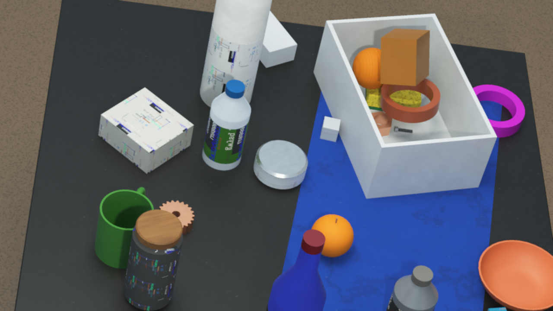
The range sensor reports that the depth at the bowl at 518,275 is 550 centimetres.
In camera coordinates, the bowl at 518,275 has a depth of 550 centimetres.
